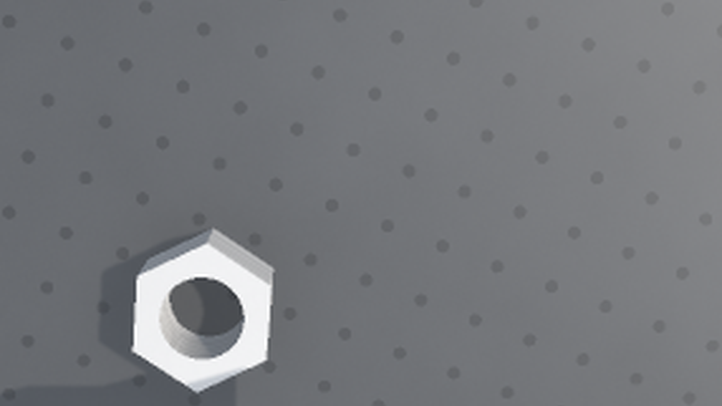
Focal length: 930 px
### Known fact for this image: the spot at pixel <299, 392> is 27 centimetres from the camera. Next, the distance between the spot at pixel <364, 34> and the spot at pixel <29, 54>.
9.2 centimetres.

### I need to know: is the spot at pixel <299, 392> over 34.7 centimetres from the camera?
No.

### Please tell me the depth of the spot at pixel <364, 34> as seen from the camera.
25.2 centimetres.

